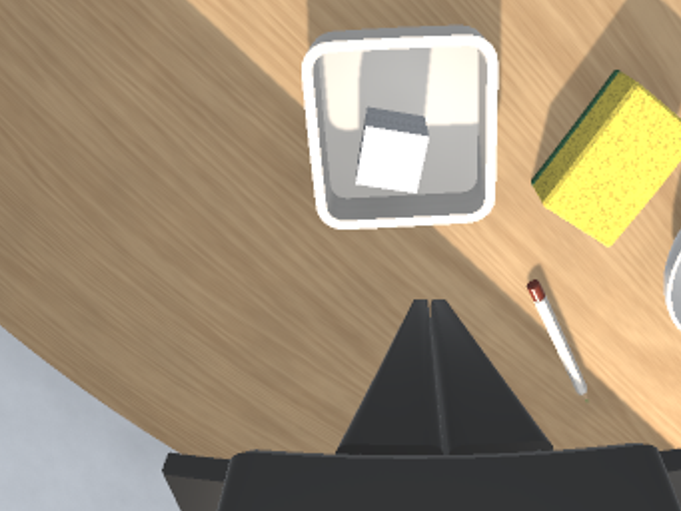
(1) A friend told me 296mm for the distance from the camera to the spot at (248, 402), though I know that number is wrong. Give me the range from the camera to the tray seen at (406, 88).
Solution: 312mm from the camera.
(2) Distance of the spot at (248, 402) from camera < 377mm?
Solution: No
